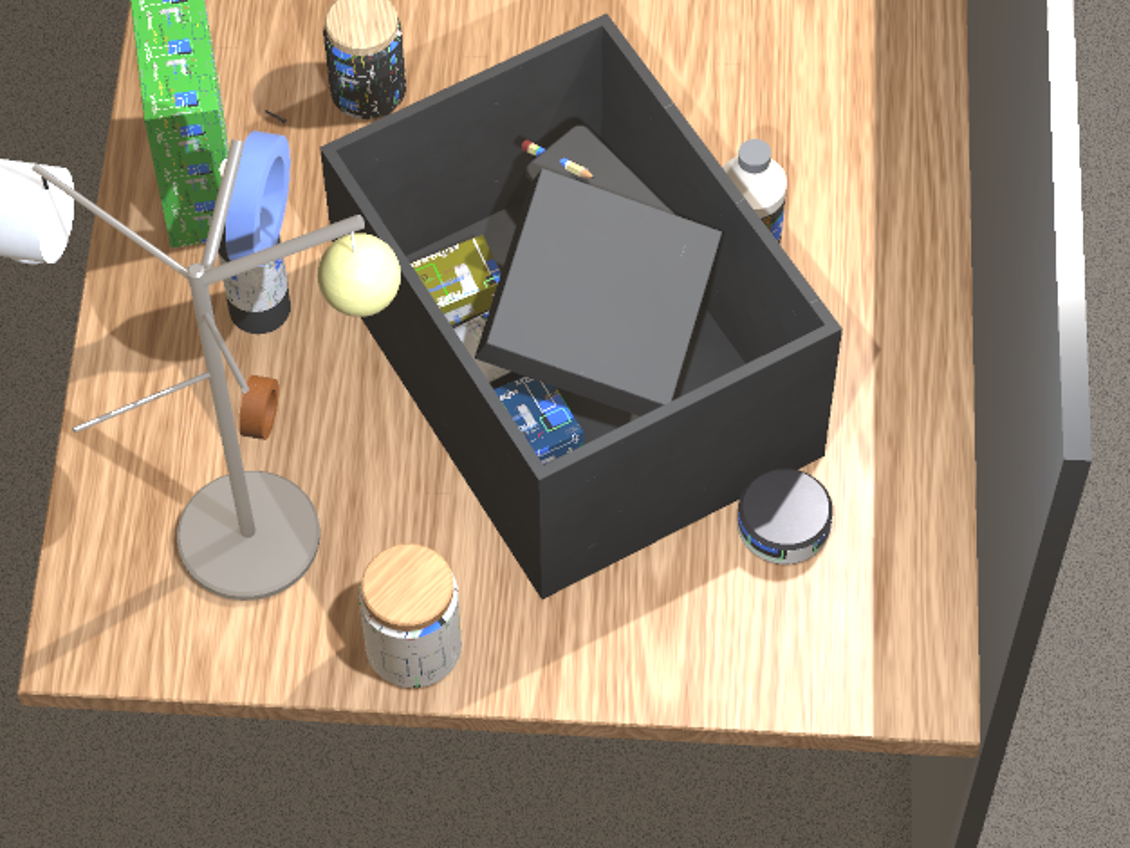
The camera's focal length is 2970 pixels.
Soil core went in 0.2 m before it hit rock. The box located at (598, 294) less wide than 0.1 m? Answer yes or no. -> No.
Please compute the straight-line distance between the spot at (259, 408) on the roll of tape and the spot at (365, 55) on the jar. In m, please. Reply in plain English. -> Around 0.7 m.
